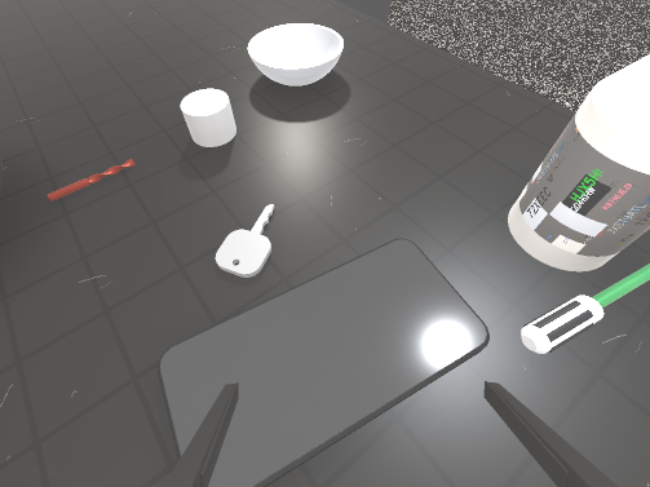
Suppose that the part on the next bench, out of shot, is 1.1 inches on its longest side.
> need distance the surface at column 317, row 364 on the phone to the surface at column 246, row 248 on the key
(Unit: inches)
3
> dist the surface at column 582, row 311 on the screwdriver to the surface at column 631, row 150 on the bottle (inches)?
2.8
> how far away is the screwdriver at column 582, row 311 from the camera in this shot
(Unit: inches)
6.3
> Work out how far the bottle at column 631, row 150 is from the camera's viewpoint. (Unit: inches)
5.2
